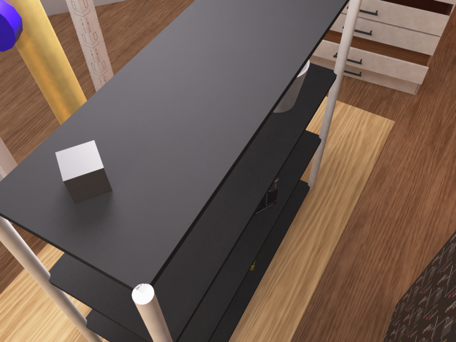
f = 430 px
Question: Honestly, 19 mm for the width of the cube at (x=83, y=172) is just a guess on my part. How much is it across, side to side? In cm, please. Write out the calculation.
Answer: Distance from the camera ≈ 35.7 cm
Edges: (62, 179), (103, 165)
Apparent span = √((103 − 62)² + (179 − 165)²) = 43 px
Physical span = distance from the camera × apparent span / focal length = 35.7 × 43 / 430 = 3.6 cm
